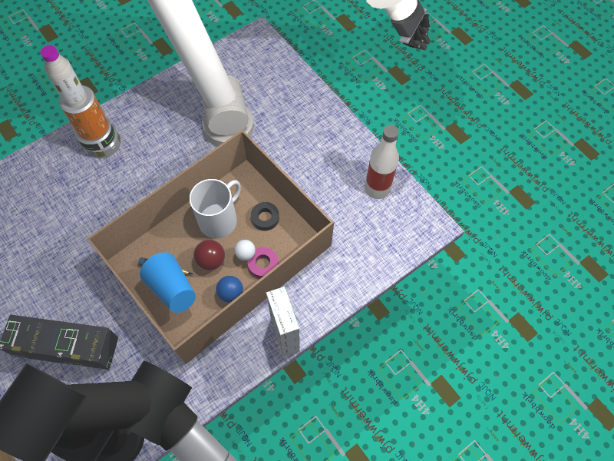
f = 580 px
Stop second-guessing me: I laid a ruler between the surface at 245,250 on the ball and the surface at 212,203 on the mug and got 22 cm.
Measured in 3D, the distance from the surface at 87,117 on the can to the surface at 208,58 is 41 cm.
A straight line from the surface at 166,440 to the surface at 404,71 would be 251.4 cm long.
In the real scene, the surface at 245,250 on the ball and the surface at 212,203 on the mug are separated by 22 cm, point to point.
